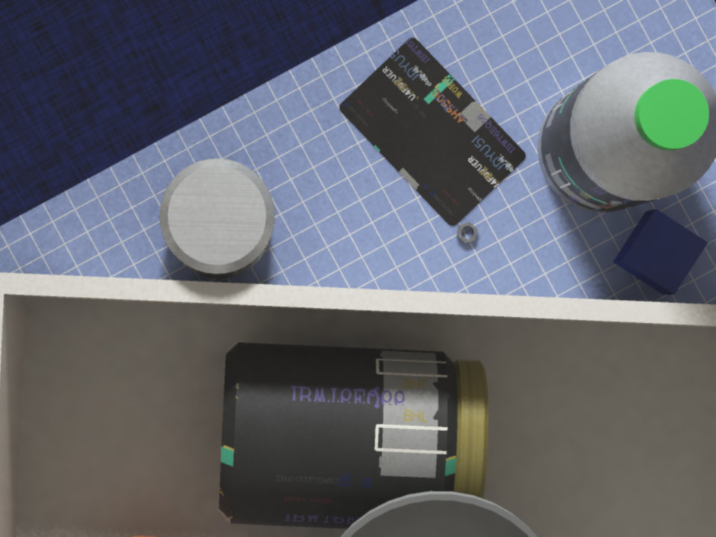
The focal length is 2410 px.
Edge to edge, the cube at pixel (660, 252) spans 3.4 centimeters.
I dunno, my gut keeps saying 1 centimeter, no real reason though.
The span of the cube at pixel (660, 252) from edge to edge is 3.4 centimeters.
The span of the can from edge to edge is 5.4 centimeters.
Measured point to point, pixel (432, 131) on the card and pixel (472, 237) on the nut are 5.8 centimeters apart.
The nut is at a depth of 123 centimeters.
